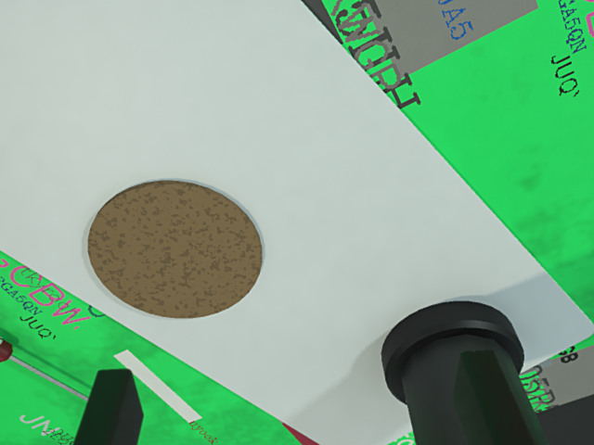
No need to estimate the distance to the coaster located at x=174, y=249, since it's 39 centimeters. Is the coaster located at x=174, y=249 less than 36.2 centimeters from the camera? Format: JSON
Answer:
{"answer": false}
